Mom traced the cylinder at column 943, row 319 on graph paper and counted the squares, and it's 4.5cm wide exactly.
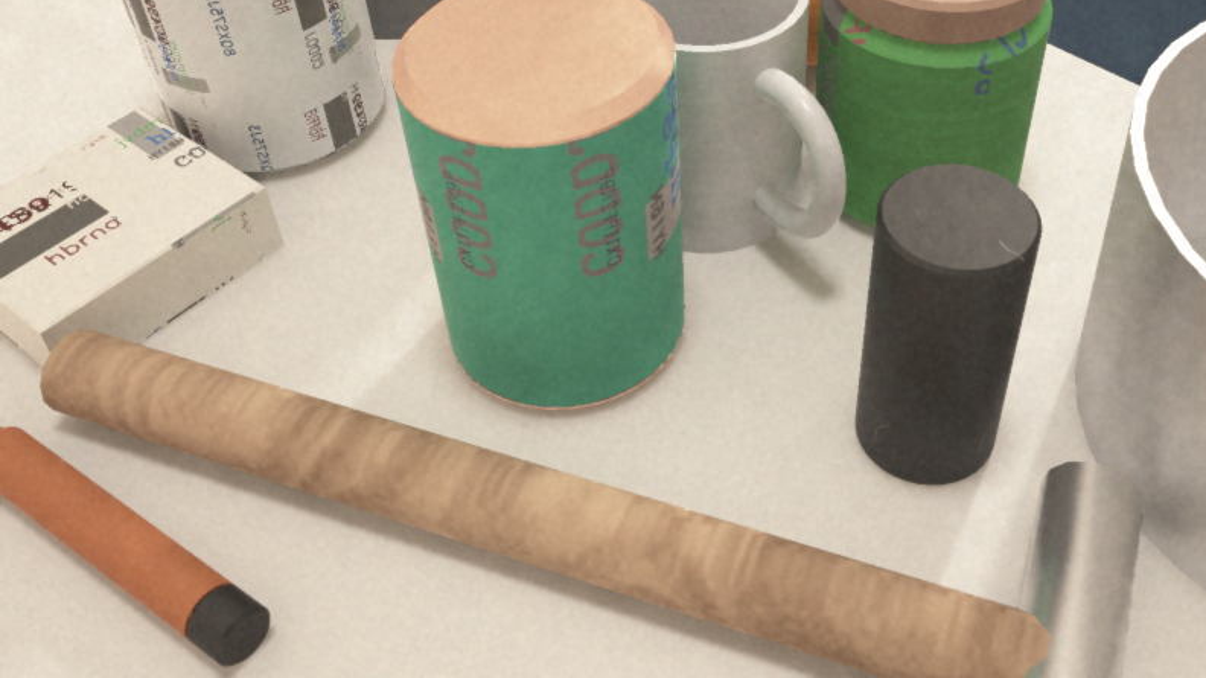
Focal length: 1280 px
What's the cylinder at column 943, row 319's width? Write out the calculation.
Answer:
True size = 4.5 cm (from the question)
So the width is 4.5 cm.
